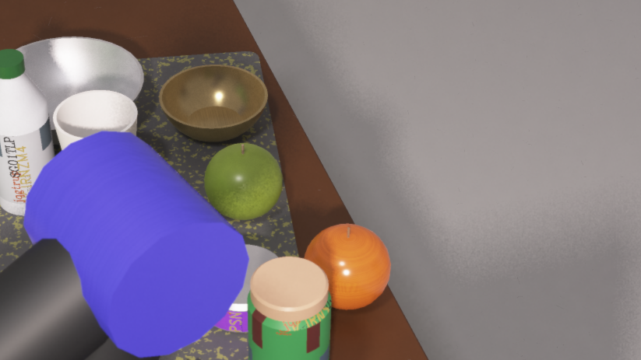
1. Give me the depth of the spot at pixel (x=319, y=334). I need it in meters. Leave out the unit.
0.995
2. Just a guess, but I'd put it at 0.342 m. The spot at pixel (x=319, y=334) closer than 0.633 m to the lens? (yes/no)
No
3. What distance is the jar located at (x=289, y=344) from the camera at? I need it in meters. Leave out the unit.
0.987
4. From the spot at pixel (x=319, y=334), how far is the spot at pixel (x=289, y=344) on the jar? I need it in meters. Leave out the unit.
0.025
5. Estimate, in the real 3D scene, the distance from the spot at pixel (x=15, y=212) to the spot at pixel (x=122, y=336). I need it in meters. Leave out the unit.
0.619
